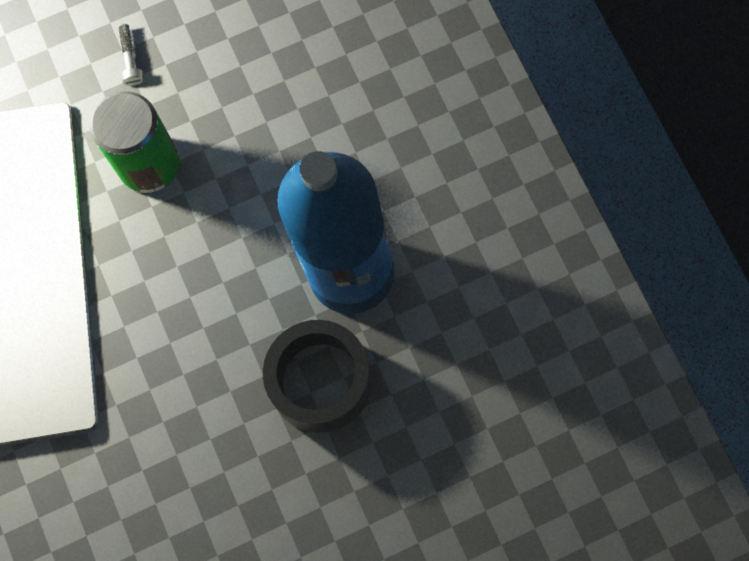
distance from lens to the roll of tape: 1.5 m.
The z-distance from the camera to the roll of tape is 1.5 m.
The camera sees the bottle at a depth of 1.3 m.
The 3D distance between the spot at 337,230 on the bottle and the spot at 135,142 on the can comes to 0.3 m.
